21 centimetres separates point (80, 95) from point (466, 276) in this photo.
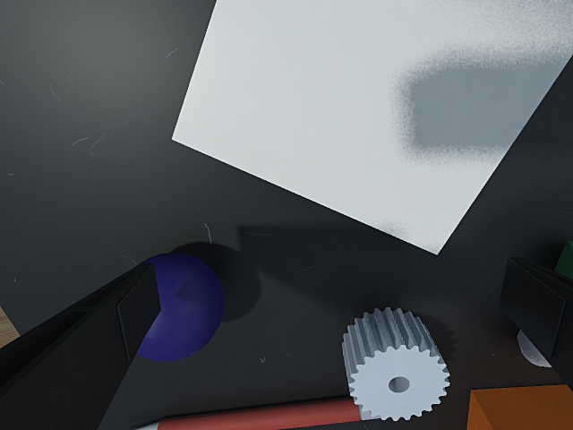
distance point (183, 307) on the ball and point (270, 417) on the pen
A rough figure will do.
It comes to 11 centimetres.
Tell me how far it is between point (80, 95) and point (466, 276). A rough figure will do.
No need to estimate: it's 21 centimetres.
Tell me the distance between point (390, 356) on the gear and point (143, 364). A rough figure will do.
Straight line: 15 centimetres.
